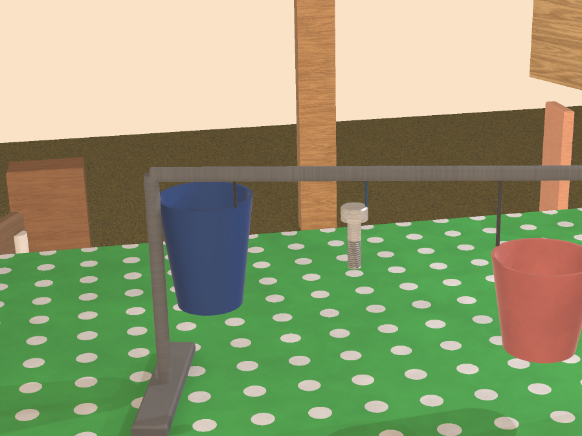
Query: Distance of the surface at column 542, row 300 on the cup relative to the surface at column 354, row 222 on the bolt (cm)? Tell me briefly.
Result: roughly 16.4 centimeters
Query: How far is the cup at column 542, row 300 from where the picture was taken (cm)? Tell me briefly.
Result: Depth: 82.5 centimeters.
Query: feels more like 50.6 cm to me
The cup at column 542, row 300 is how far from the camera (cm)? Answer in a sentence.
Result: It's about 82.5 centimeters away.
